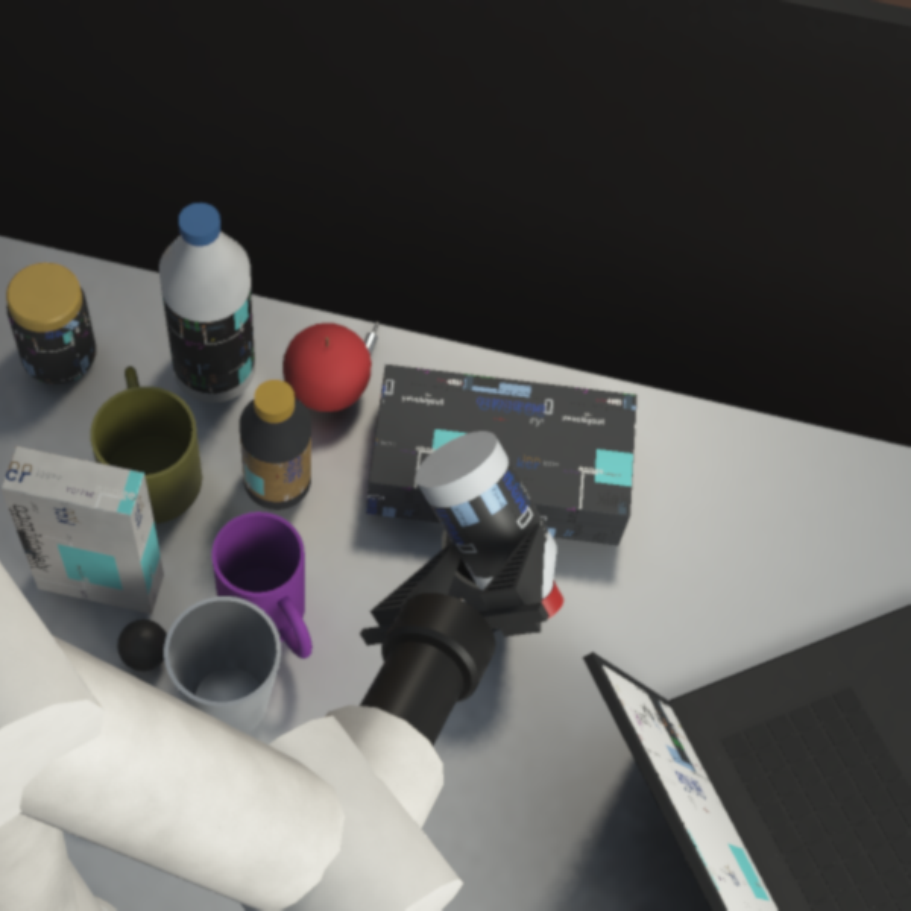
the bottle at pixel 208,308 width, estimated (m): 0.067
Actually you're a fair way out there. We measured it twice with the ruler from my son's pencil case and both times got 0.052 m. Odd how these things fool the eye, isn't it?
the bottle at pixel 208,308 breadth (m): 0.052
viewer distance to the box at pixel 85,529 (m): 0.903
